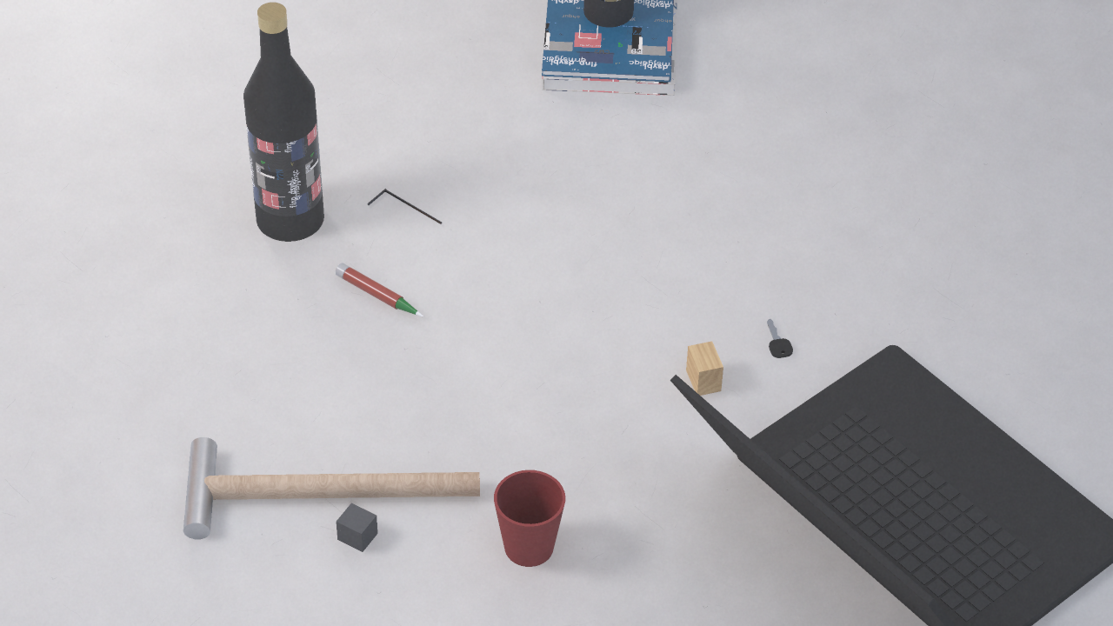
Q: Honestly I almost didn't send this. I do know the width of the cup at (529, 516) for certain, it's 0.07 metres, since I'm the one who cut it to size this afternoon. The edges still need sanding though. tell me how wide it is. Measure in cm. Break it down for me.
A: Real span: about 7.0 cm (from the question)
So the width is 7.0 cm.
